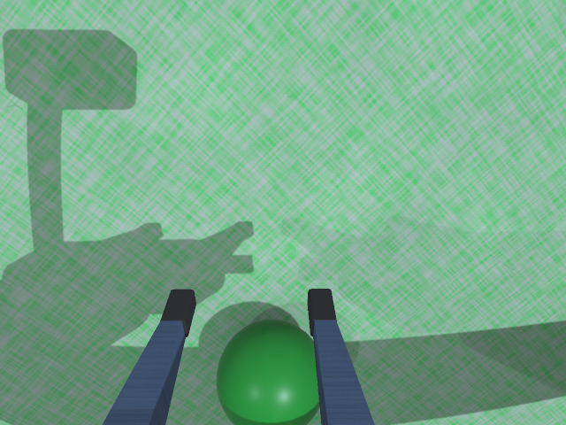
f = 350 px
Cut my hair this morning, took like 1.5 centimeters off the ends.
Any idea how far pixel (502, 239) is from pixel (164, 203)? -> 22.2 centimeters
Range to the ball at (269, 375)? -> 18.6 centimeters
